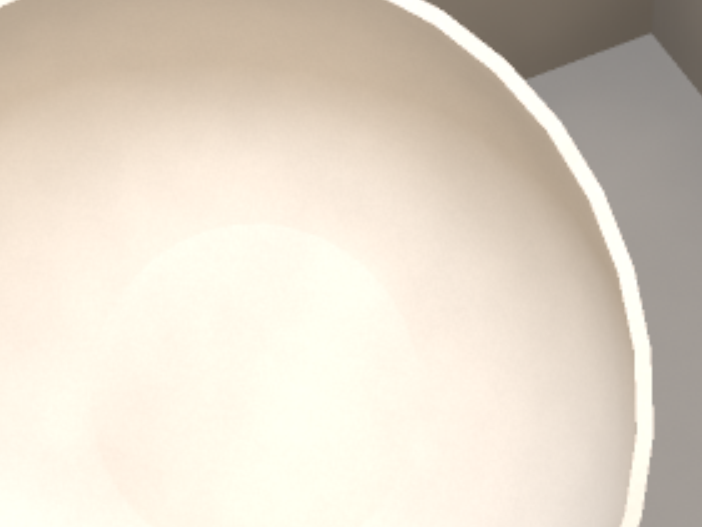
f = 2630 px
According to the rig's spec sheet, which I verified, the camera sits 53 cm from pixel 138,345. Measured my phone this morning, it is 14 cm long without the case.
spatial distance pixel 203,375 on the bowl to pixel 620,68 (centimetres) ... 24
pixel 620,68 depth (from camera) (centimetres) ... 73
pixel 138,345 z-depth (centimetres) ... 53
